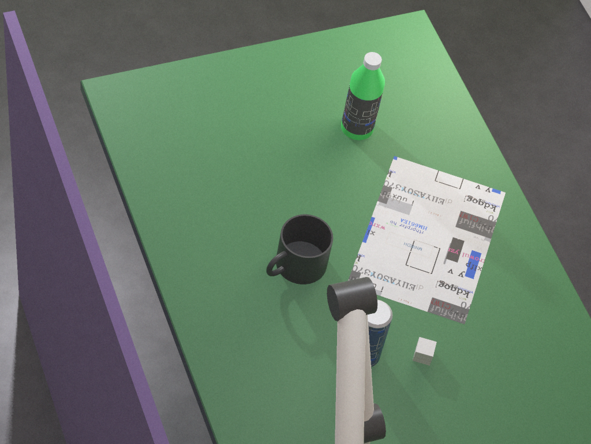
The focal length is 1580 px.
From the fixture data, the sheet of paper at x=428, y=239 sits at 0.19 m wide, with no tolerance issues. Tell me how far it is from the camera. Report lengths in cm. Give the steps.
Actual size = 19.0 cm (as stated)
Edge pixels: (370, 220), (484, 258)
Size in pixels = √((484 − 370)² + (258 − 220)²) = 120 px
Depth = focal length × actual size / size in pixels = 1580 × 19.0 / 120 = 250.2 cm
